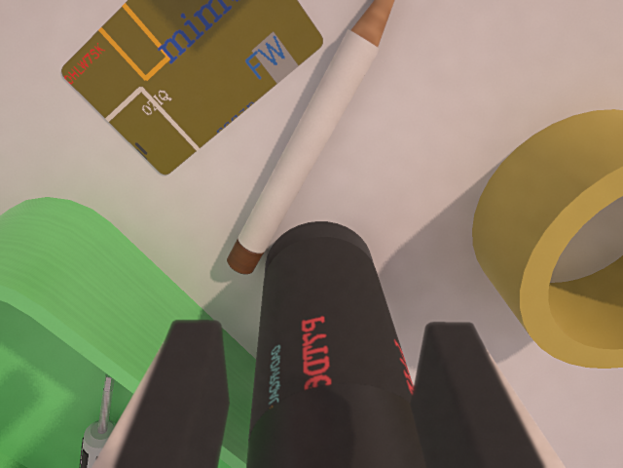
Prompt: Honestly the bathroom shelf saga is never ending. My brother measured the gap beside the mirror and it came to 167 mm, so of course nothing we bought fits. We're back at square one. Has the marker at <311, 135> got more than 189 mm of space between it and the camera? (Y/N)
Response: N.

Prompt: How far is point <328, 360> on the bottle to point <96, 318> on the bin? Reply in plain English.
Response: About 90 mm apart.

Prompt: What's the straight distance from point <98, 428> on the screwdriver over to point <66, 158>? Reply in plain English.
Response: Just about 149 mm.

